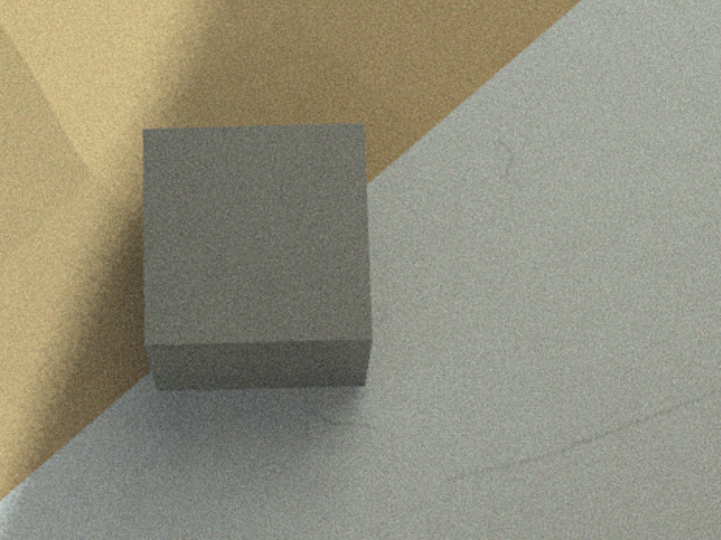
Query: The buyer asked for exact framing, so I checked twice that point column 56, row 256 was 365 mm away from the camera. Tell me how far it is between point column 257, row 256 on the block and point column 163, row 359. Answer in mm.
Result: 21 millimetres.
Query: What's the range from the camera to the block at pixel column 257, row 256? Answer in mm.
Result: 332 millimetres.
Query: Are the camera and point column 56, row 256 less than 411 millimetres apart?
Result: Yes.
